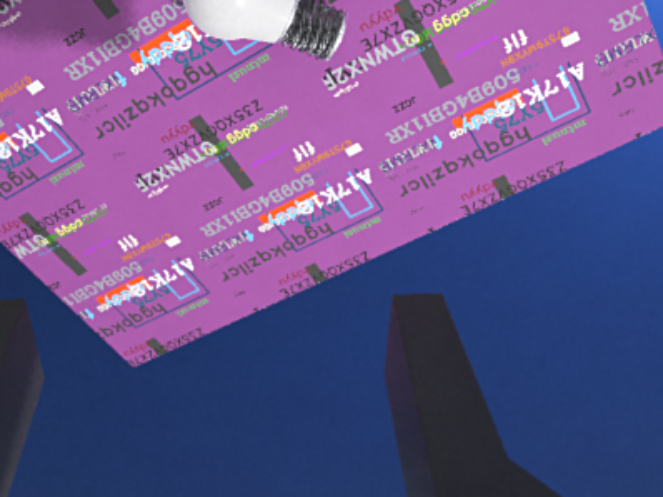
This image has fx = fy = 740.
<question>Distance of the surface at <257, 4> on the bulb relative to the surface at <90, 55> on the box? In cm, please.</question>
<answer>Looks like 6.6 cm.</answer>
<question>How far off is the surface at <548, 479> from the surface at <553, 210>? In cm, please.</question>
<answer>Roughly 19 cm in a straight line.</answer>
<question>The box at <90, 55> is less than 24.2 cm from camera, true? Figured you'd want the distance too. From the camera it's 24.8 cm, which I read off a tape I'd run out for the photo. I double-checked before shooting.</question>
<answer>No</answer>
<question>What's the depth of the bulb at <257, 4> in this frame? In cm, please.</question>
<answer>21.5 cm.</answer>
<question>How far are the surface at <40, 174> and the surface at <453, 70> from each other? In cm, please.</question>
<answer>Straight line: 16 cm.</answer>
